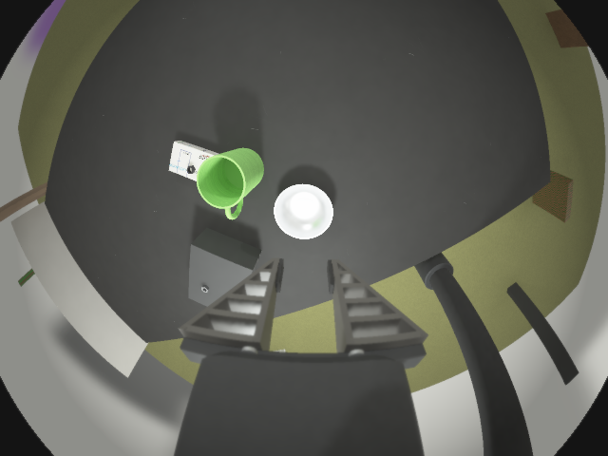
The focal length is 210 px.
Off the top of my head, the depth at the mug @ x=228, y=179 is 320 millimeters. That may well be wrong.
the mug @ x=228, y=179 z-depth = 403 millimeters
